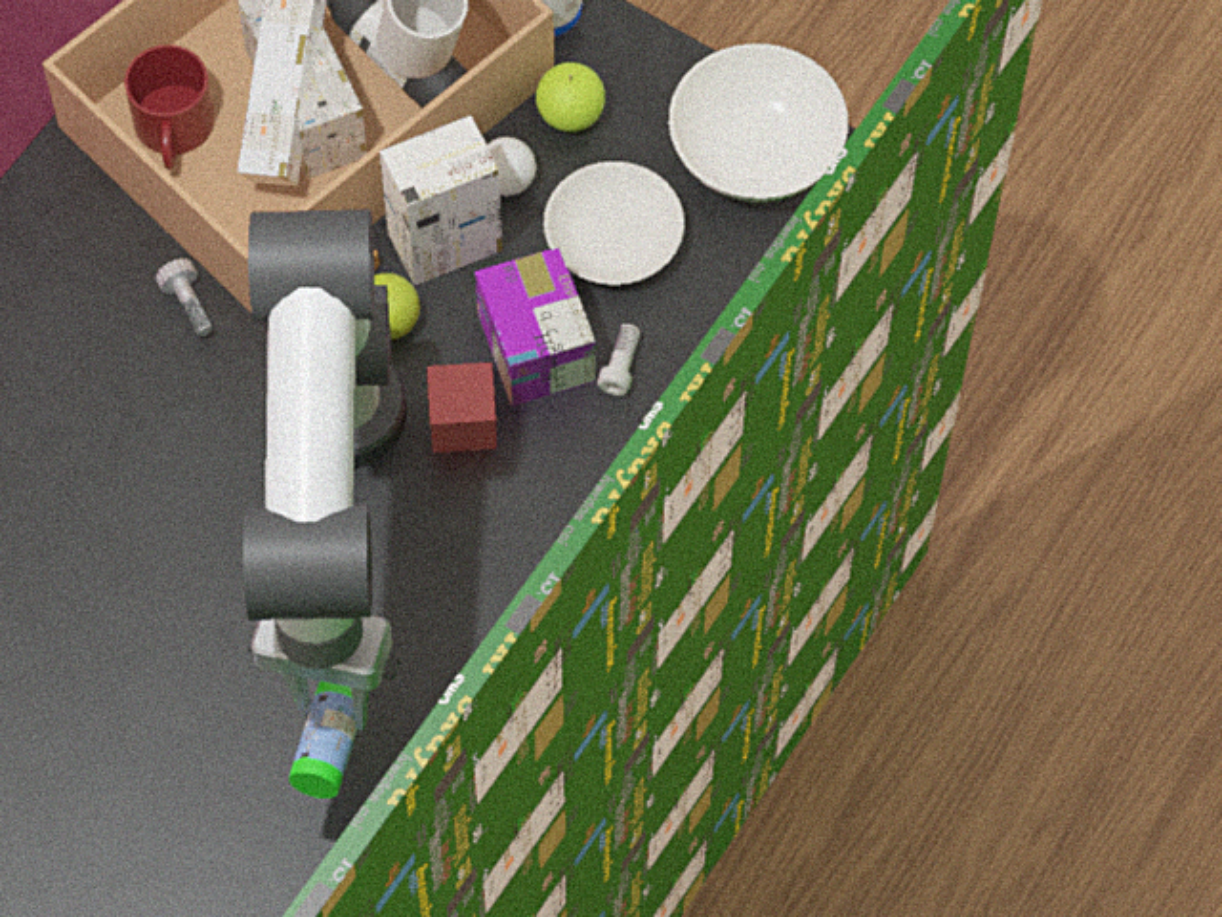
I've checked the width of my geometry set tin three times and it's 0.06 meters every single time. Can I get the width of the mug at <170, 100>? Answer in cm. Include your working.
Depth ~ 352.3 cm
Opposite edges: (132, 114), (211, 97)
Size in pixels = sqrt((211 - 132)**2 + (114 - 97)**2) = 81 px
Focal length ~ 3580 px
Real size = depth * size in pixels / focal length = 352.3 * 81 / 3580 = 8.0 cm
